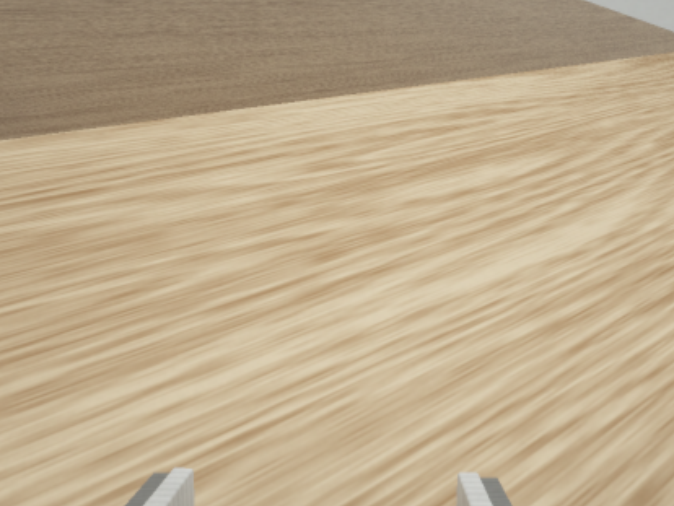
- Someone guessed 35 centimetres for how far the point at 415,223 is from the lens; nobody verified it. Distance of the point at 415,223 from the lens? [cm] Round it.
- 25 centimetres.
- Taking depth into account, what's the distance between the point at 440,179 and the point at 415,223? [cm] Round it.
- 5 centimetres.
